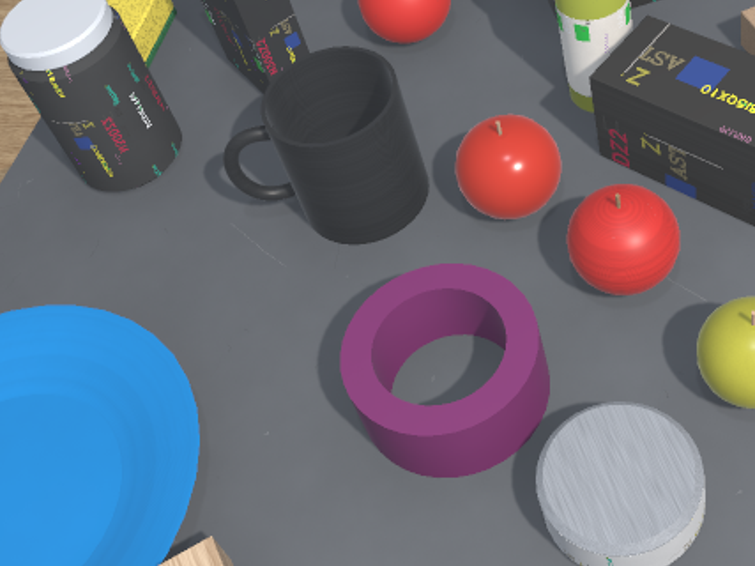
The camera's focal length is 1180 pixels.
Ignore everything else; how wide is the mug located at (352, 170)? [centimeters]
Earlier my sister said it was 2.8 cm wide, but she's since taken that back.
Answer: 12.5
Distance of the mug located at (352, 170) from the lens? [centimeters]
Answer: 71.4
